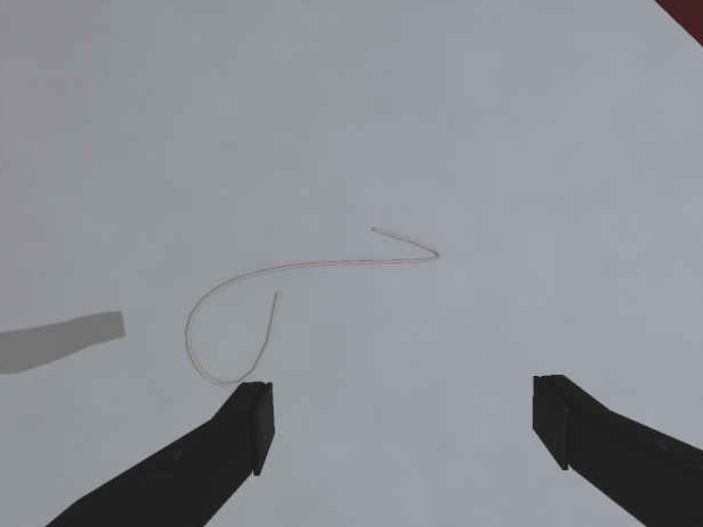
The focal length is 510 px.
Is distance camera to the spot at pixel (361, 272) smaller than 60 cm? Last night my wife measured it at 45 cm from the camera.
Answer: yep
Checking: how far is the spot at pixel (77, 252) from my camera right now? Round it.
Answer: Depth: 42 cm.
